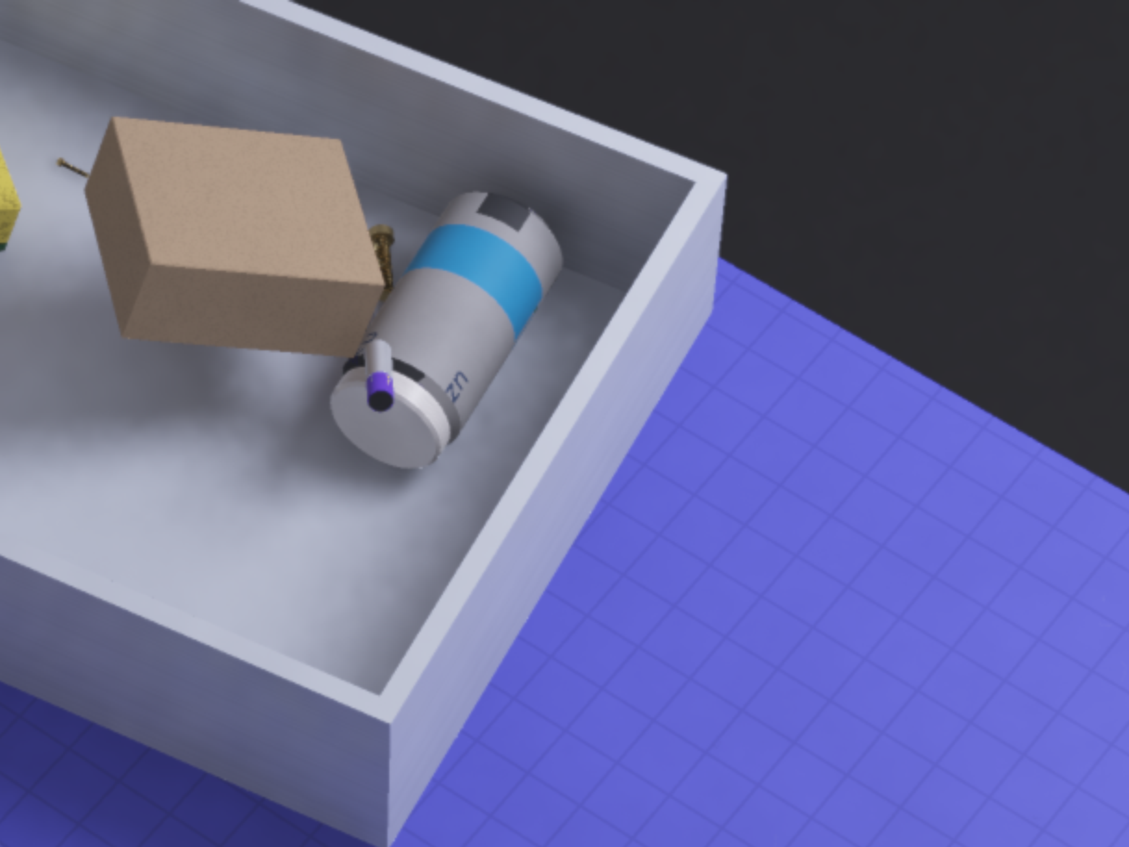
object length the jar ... 16 cm
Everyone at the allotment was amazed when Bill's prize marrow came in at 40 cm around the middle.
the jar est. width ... 7 cm
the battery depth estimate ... 274 cm
